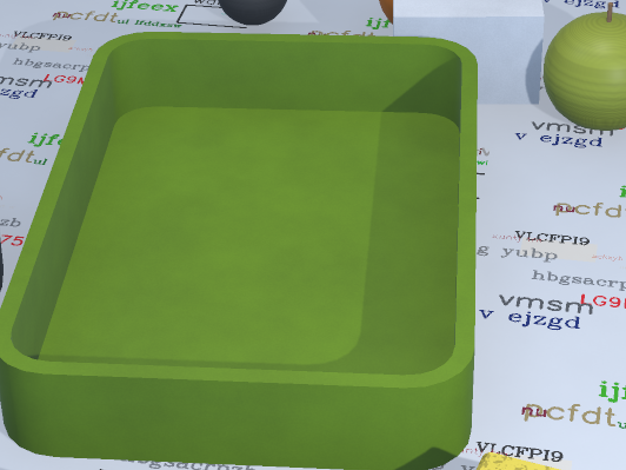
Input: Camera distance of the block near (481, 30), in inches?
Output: 37.1 inches.
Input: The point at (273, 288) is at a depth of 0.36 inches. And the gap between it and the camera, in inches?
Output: That 0.36 inches doesn't fit this picture. I'd estimate 32.7 inches.
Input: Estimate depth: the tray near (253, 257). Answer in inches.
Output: 33.5 inches.
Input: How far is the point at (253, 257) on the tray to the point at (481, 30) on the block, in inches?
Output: 7.5 inches.
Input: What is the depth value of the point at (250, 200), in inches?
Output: 35.1 inches.
